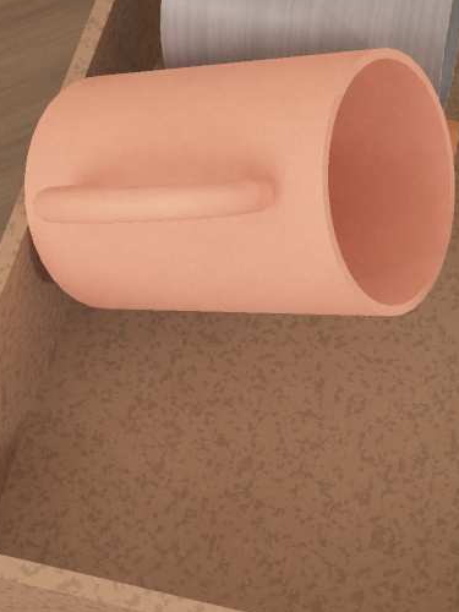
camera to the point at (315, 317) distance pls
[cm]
About 49.5 cm from the camera.
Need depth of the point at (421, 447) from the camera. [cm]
I'd say 47 cm.
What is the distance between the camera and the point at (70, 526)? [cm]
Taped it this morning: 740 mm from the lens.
It's 74 cm.
